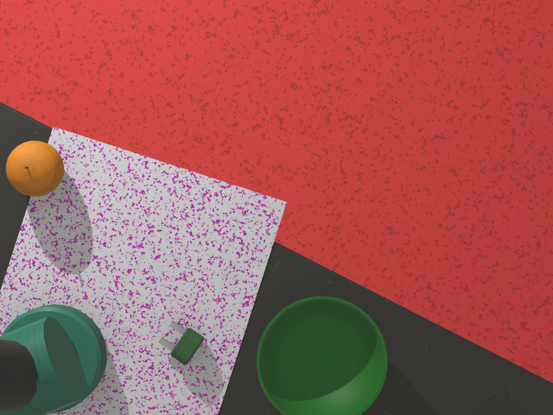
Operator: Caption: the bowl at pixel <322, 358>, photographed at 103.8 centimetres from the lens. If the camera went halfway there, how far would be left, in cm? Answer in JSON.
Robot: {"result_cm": 51.9}
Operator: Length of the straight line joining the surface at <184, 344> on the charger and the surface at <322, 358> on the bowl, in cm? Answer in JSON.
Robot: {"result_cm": 15.5}
